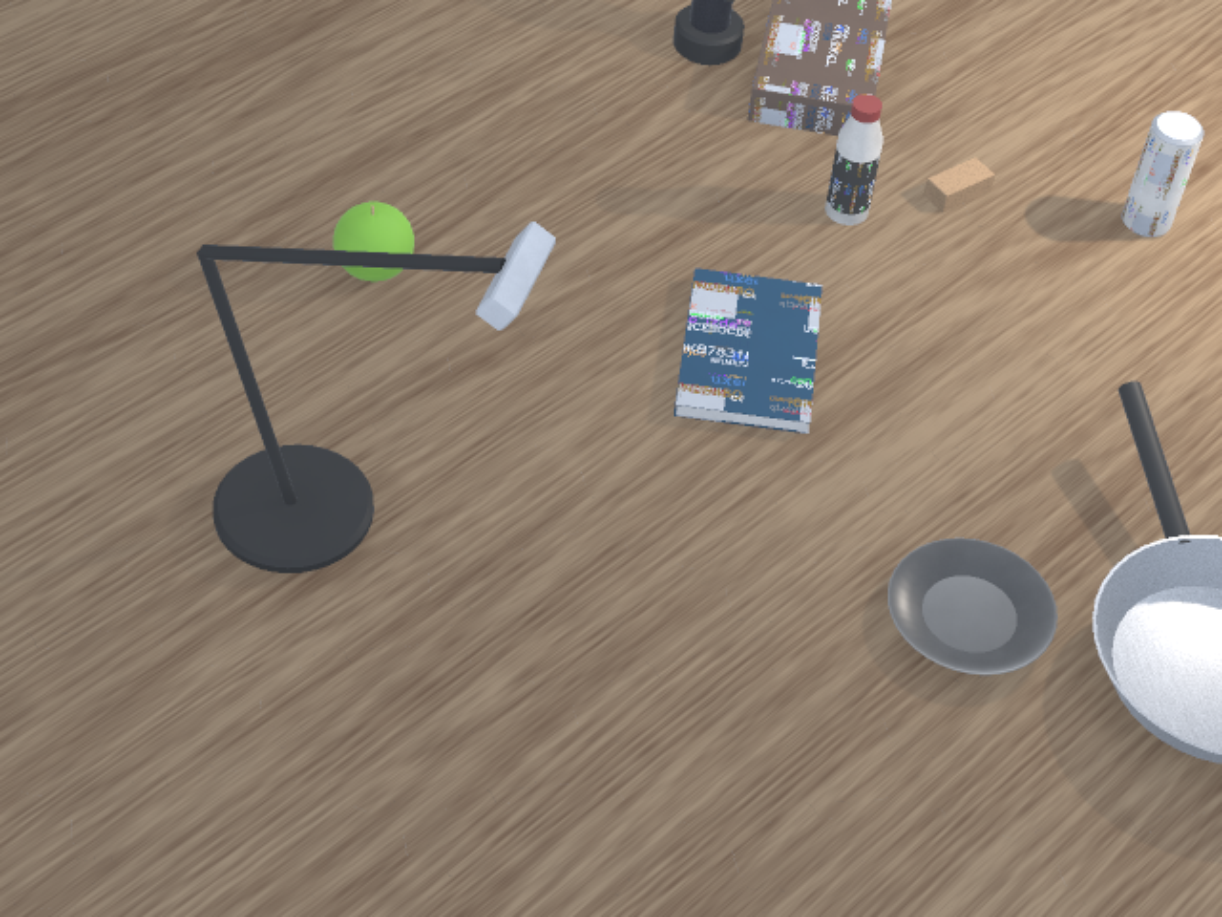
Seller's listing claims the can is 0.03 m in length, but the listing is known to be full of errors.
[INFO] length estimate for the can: 0.14 m
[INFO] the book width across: 0.13 m
